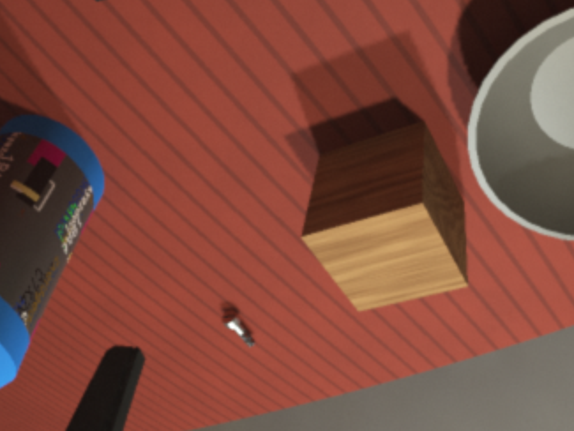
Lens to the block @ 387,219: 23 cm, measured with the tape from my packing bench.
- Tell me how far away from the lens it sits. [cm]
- 23 cm
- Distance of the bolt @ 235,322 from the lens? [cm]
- 38 cm
